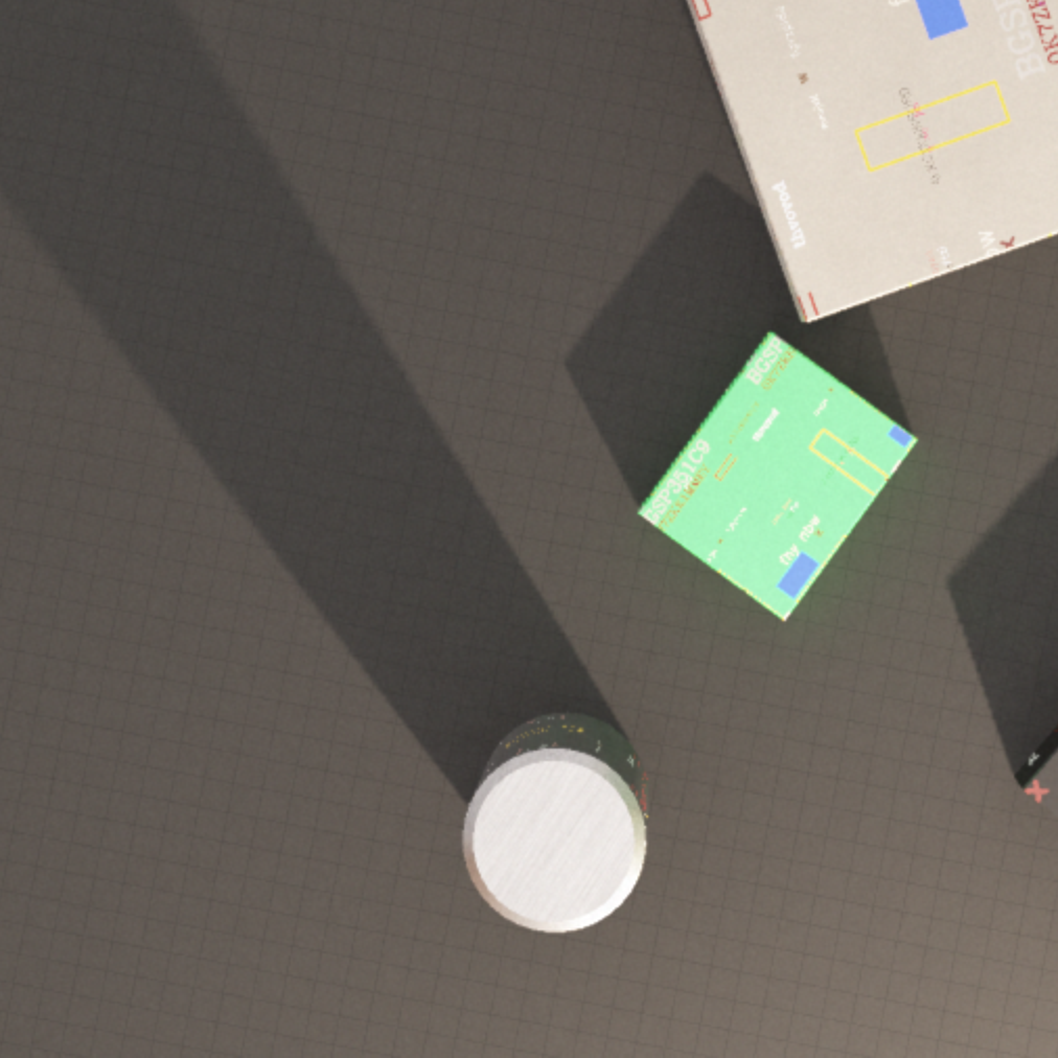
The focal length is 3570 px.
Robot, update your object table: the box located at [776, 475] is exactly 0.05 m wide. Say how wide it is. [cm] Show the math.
True size = 5.0 cm (as stated)
No estimate is needed, so the answer is 5.0 cm.
